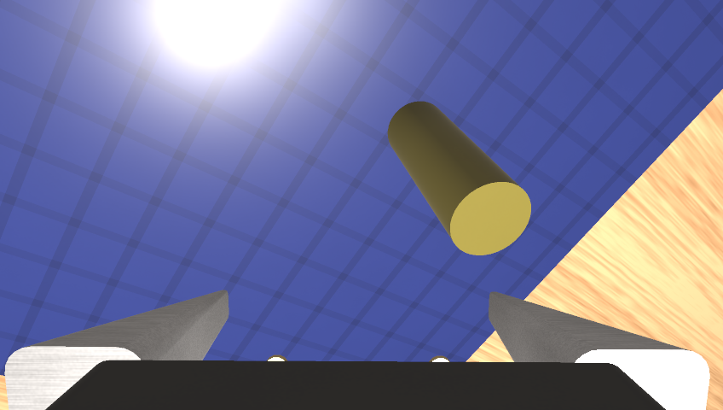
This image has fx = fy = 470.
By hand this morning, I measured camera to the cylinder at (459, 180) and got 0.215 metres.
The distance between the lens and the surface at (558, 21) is 0.293 metres.
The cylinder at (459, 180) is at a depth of 0.215 metres.
